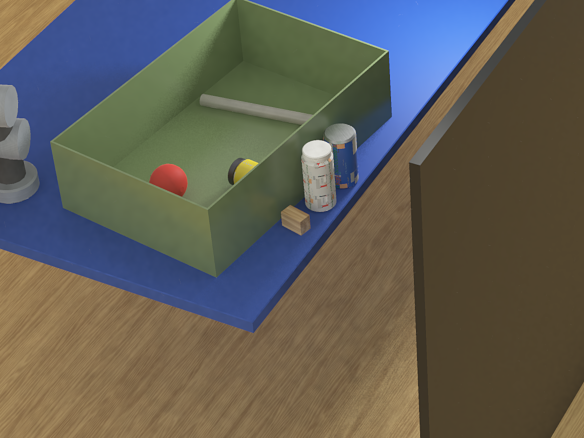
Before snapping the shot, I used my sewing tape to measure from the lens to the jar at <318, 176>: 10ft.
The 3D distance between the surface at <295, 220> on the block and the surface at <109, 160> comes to 1.2ft.
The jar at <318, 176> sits 10ft from the camera.
